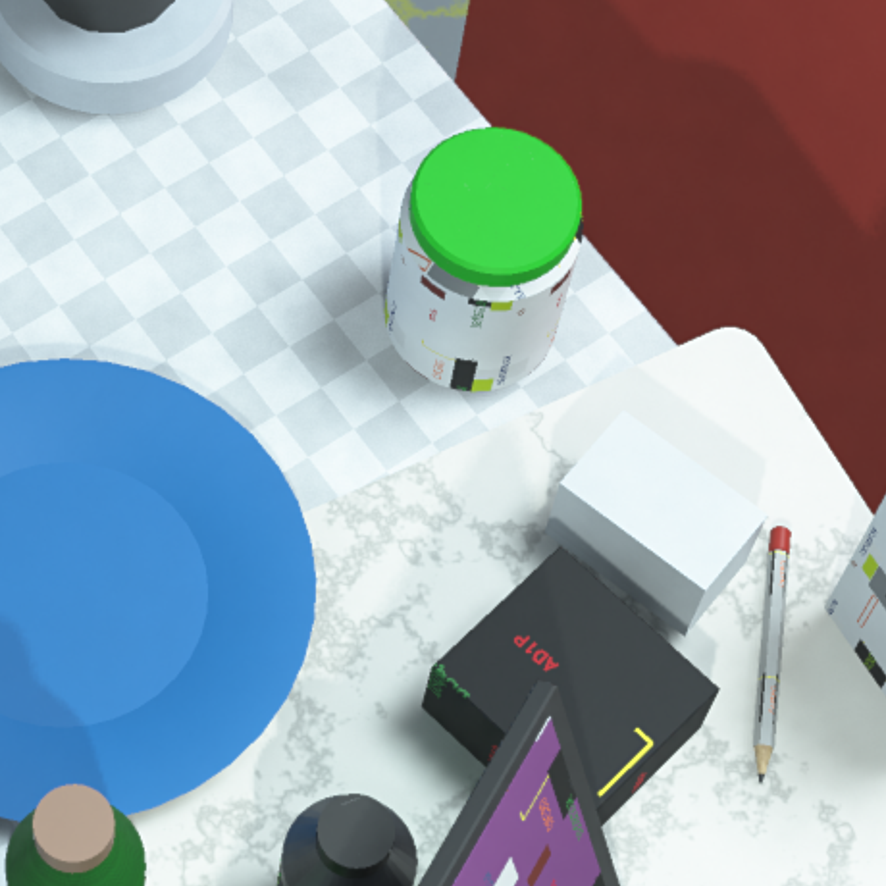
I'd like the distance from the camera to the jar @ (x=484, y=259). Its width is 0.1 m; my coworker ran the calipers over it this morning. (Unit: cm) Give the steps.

Physical size = 10.0 cm (from the question)
Edge pixels: (395, 237), (568, 280)
Apparent size = √((568 - 395)² + (280 - 237)²) = 178 px
Focal length ≈ 2930 px
Depth = focal length × physical size / apparent size = 2930 × 10.0 / 178 = 164.6 cm
